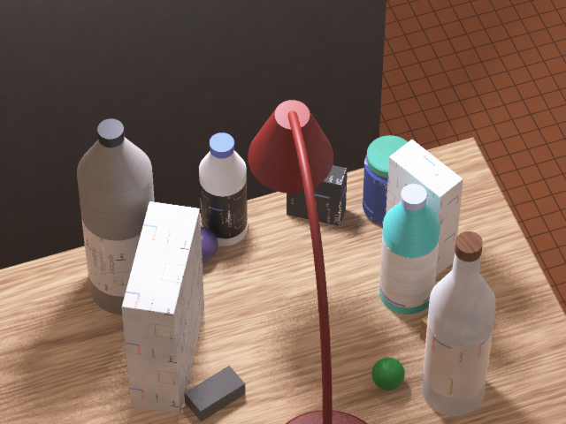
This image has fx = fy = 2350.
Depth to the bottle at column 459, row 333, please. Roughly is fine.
2.7 meters.

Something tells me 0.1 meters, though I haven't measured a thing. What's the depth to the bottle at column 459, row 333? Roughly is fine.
2.7 meters.

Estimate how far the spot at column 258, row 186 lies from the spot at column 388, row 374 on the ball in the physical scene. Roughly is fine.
0.8 meters.

